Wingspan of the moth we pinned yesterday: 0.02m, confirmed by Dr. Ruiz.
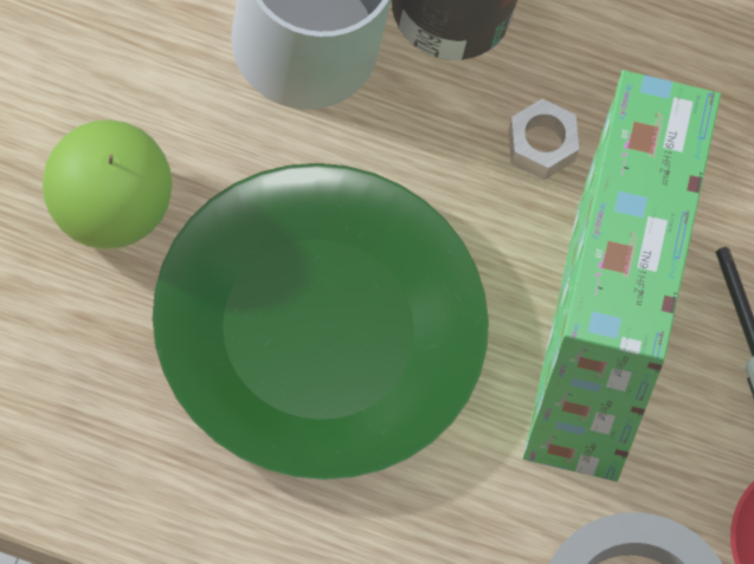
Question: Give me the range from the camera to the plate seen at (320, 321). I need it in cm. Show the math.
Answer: Real size ≈ 19.7 cm
Edge pixels: (157, 278), (482, 364)
Apparent size = sqrt((482 - 157)^2 + (364 - 278)^2) = 336 px
Focal length ≈ 6480 px
Depth = focal length * real size / apparent size = 6480 * 19.7 / 336 = 379.9 cm
